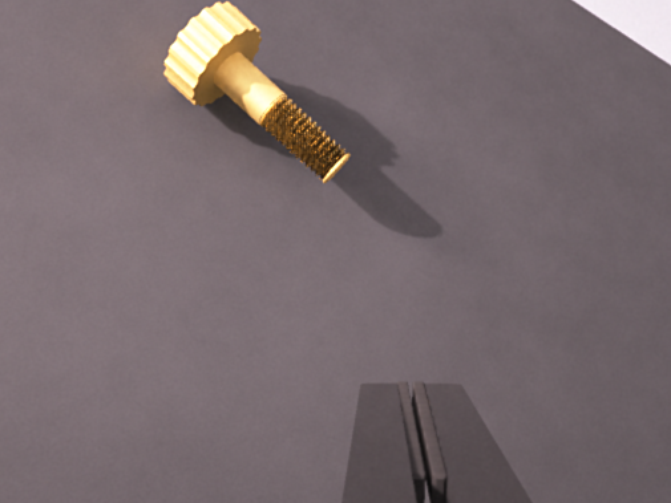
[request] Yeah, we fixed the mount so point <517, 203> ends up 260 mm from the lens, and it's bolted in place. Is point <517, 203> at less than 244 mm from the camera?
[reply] no
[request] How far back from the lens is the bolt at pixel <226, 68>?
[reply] 187 mm
